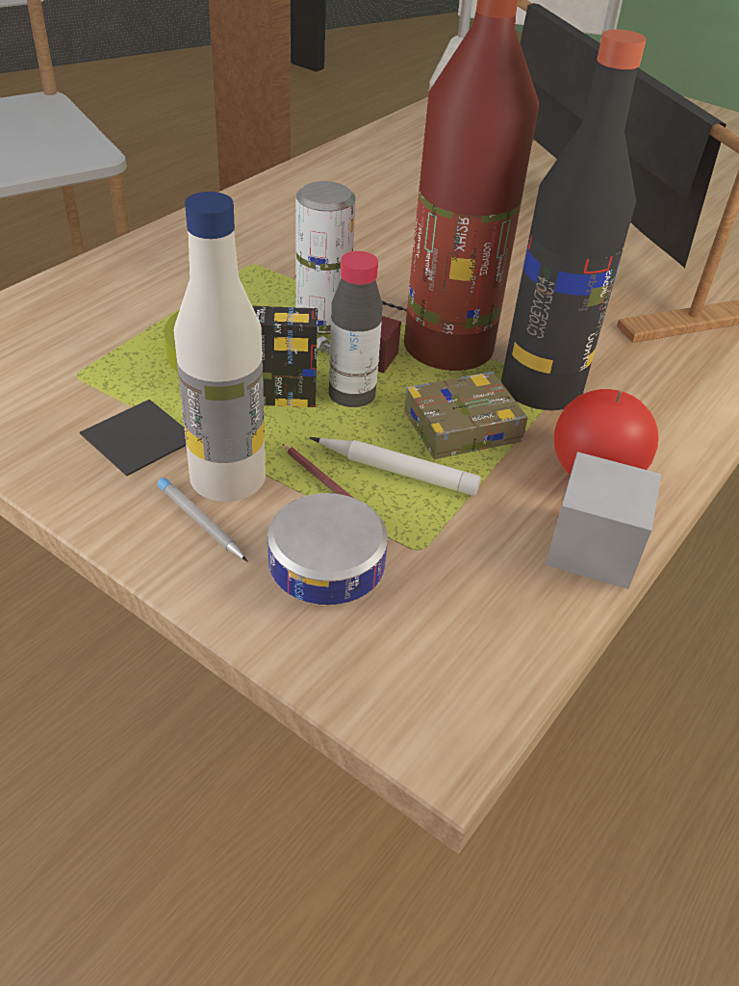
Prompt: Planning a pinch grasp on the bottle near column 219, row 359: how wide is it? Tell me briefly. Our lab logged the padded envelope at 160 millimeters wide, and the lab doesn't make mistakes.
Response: 57 millimeters

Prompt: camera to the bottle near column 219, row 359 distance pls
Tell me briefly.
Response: Estimated at 606 millimeters.

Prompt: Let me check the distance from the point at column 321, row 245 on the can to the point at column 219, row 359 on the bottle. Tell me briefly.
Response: Just about 243 millimeters.

